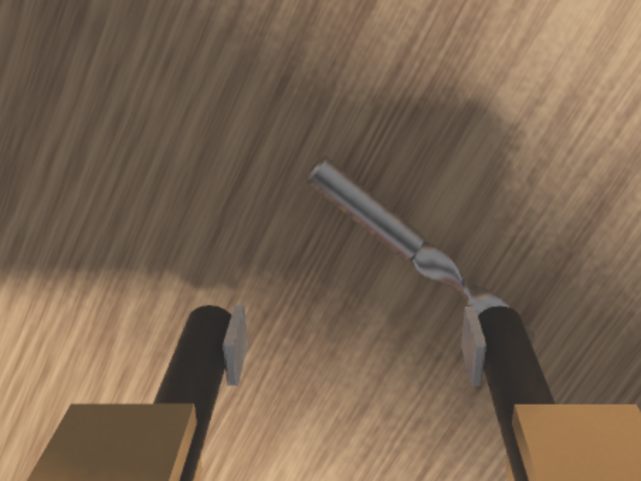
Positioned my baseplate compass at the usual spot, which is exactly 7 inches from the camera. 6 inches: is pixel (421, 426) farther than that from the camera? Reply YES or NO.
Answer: YES.
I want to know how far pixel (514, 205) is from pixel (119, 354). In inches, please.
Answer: Roughly 4 inches.
